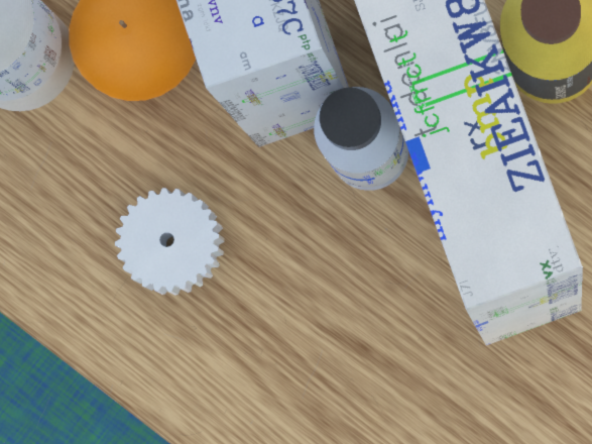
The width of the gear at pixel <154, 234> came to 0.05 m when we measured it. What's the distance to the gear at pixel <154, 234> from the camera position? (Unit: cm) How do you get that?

True size = 5.0 cm (as stated)
Edge pixels: (129, 215), (210, 268)
Size in the image = sqrt((210 - 129)^2 + (268 - 215)^2) = 97 px
Focal length: about 2720 px
Depth = focal length * true size / size in the image = 2720 * 5.0 / 97 = 140.2 cm
